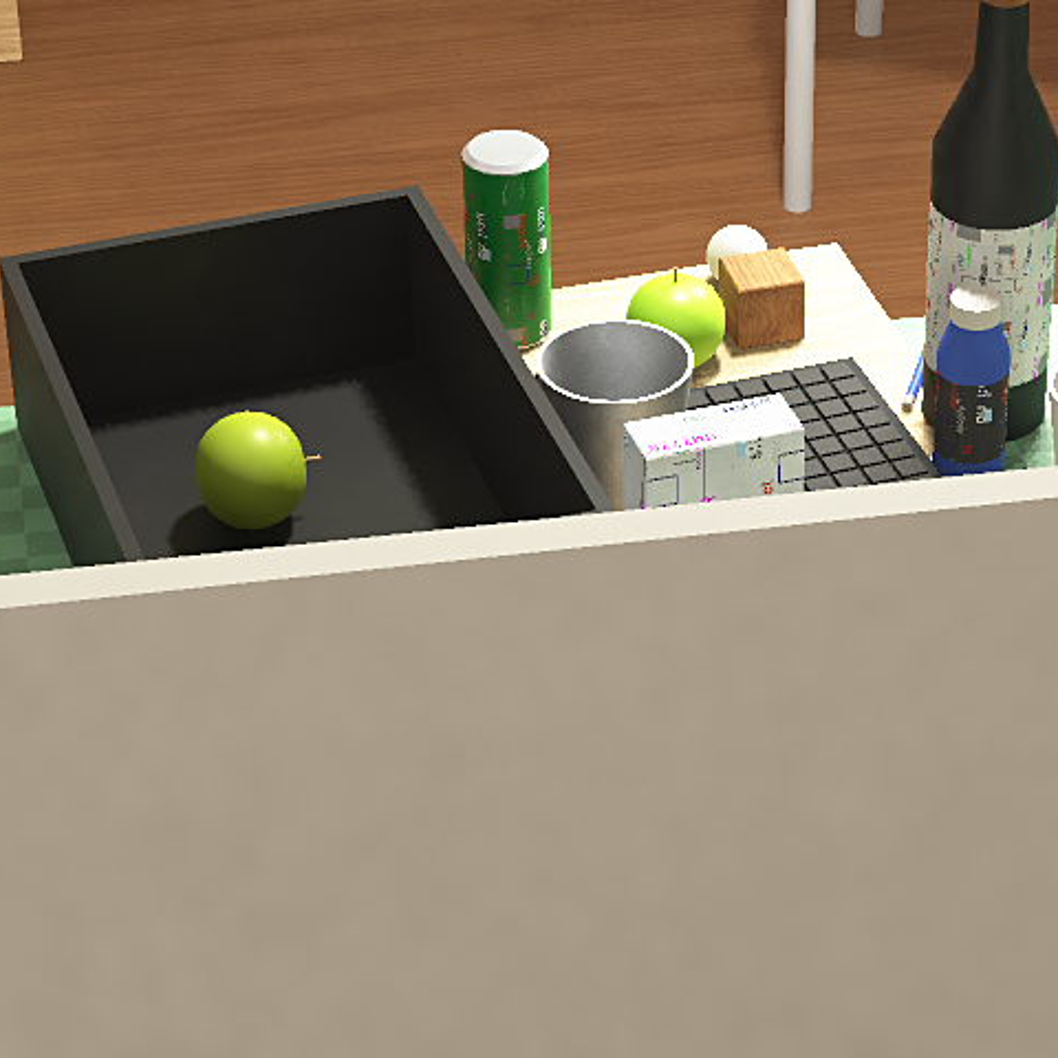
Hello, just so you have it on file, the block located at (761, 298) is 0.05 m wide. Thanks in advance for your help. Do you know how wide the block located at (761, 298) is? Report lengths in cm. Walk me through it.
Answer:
Actual size = 5.0 cm (as stated)
There's nothing to calculate: the width is 5.0 cm.
